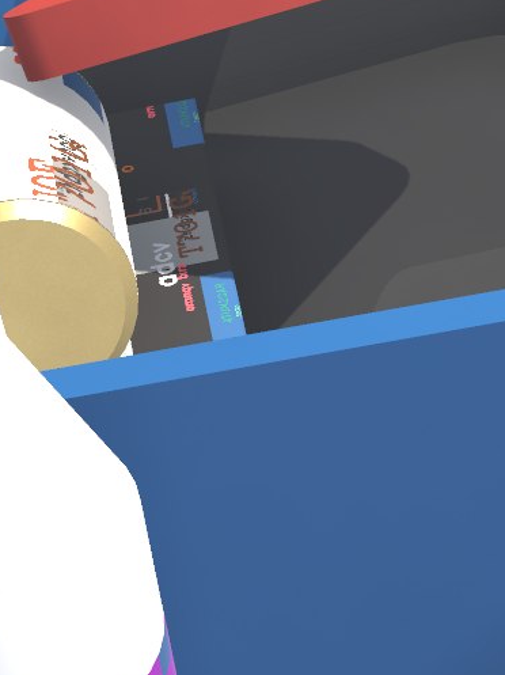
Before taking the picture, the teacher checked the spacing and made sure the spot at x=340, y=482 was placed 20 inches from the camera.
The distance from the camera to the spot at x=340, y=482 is 20 inches.
